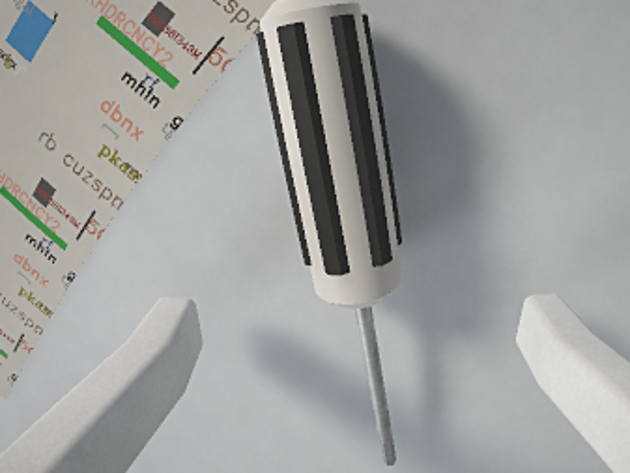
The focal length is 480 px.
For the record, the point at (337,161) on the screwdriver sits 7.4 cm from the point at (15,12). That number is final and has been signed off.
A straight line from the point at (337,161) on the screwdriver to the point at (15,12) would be 7.4 cm long.
